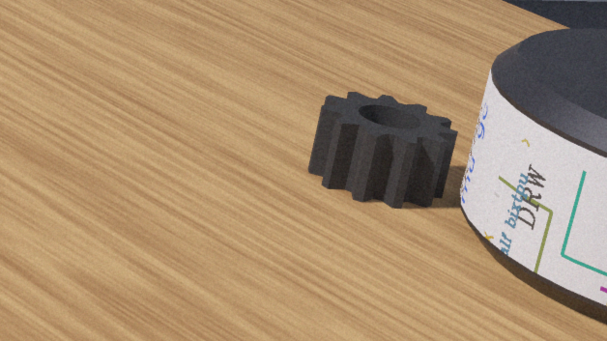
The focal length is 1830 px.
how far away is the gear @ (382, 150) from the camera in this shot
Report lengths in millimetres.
351 mm
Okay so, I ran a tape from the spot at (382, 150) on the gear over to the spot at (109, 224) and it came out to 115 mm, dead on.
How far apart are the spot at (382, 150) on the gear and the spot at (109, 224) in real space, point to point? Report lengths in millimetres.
115 mm
